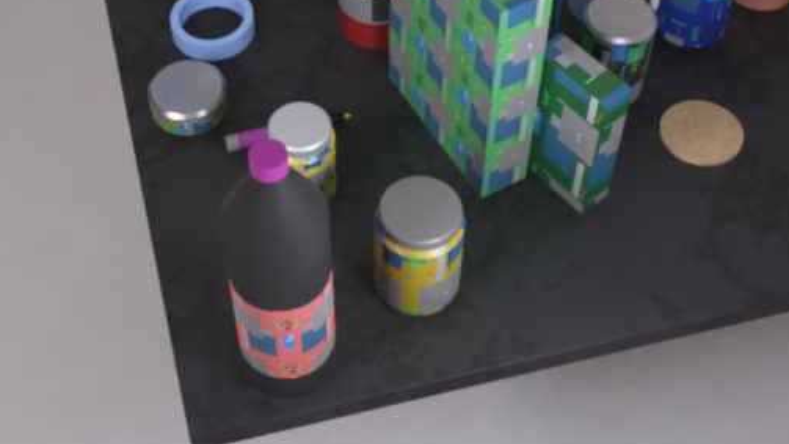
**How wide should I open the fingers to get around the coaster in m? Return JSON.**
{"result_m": 0.09}

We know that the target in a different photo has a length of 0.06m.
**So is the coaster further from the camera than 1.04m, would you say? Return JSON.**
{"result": true}

